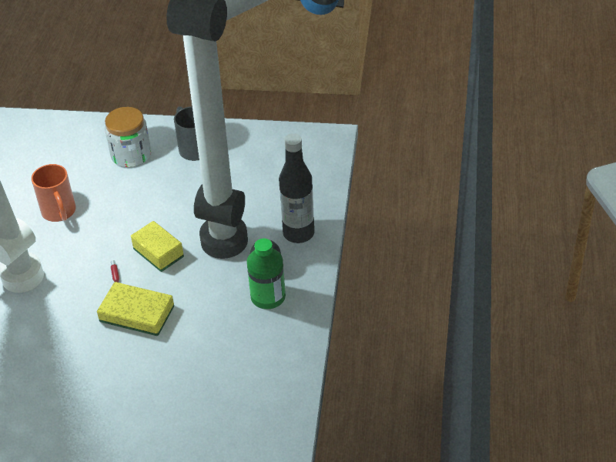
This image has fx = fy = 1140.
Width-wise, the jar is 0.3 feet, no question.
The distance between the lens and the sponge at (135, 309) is 7.5 feet.
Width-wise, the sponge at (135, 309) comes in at 0.3 feet.
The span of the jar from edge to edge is 0.3 feet.
